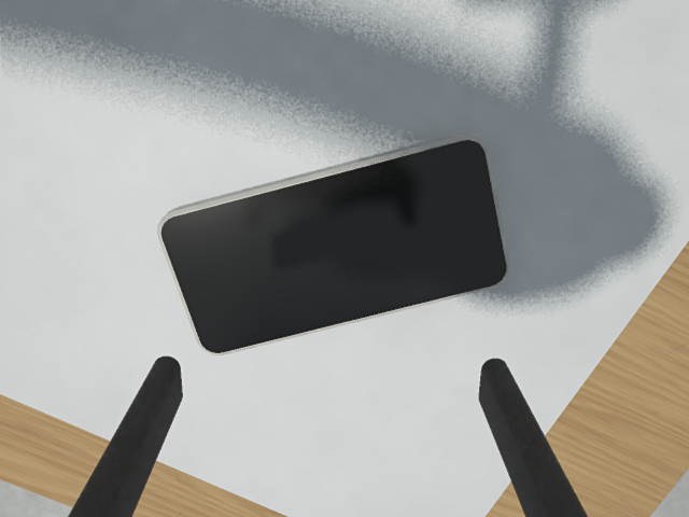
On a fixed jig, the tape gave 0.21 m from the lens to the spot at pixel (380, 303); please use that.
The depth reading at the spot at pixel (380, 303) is 0.21 m.
